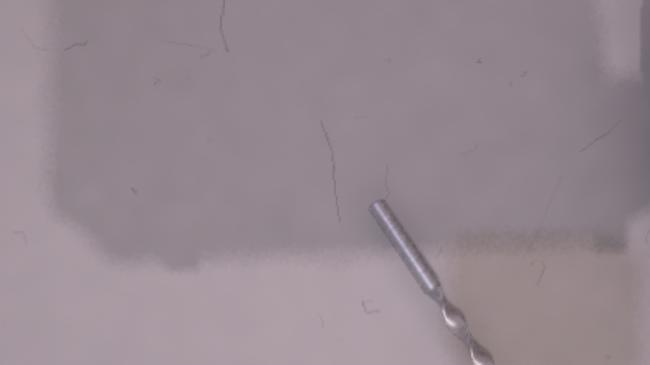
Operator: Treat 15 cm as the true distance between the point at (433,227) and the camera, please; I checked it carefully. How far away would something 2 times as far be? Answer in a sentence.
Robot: It works out to 30 cm.
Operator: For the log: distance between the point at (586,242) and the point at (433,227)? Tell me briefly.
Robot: 3.2 cm
